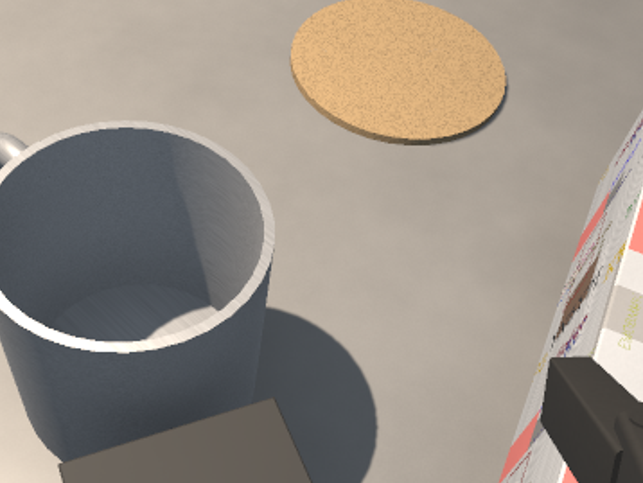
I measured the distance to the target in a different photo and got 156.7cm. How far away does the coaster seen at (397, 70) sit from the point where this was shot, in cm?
40.2cm
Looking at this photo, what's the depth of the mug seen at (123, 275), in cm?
29.6cm
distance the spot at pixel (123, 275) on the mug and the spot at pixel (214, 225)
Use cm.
5.3cm
